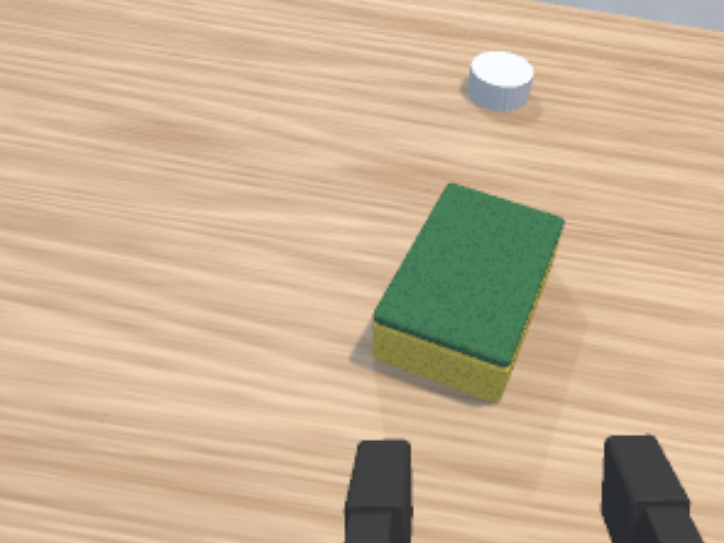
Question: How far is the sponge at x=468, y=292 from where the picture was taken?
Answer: 34 centimeters

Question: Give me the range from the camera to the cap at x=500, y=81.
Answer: 48 centimeters

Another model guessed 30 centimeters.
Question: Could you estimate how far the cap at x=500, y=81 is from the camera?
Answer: 48 centimeters

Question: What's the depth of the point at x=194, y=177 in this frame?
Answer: 44 centimeters

